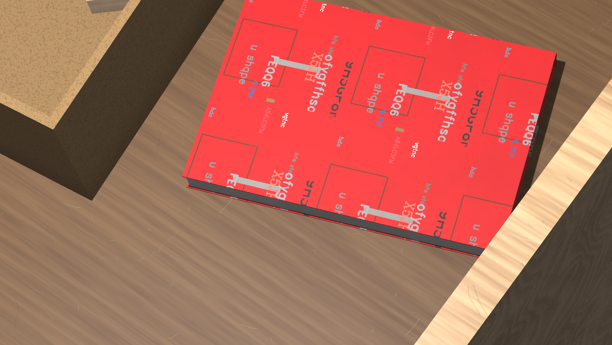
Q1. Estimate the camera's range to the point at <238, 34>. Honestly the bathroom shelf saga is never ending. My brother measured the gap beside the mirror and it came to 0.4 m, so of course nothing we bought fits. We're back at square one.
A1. 1.4 m from the camera.

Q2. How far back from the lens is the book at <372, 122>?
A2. Somewhere near 1.4 m.

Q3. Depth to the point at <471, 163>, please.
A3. Looks like 1.3 m.

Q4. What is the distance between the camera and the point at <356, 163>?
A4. 1.4 m.

